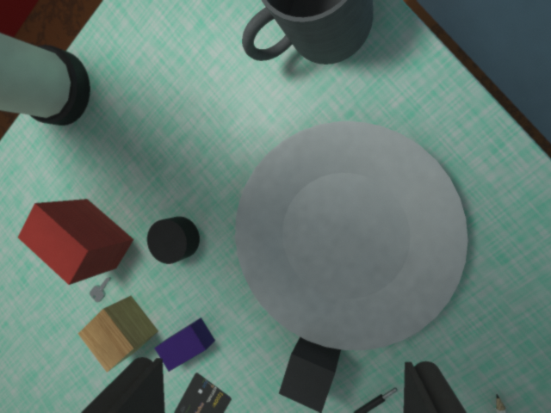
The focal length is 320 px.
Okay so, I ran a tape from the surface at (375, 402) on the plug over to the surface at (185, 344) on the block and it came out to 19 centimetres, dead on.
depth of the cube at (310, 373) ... 27 centimetres.
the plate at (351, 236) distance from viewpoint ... 28 centimetres.
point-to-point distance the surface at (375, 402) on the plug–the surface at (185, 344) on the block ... 19 centimetres.
